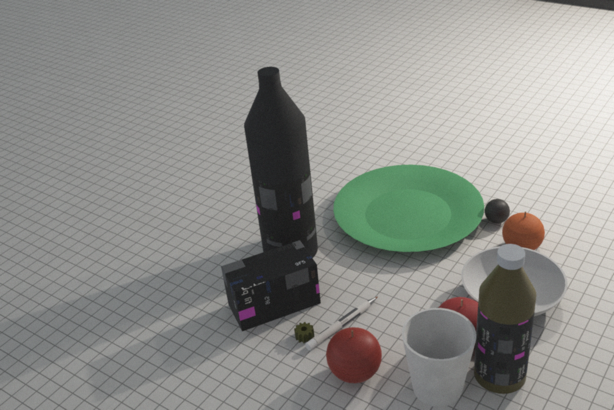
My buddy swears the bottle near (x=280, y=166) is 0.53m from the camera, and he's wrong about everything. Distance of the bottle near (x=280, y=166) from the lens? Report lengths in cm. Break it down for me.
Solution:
True size ≈ 8.6 cm
Edge pixels: (250, 166), (309, 160)
Apparent size = sqrt((309 - 250)^2 + (166 - 160)^2) = 59 px
Focal length ≈ 740 px
Depth = focal length * true size / apparent size = 740 * 8.6 / 59 = 107.9 cm
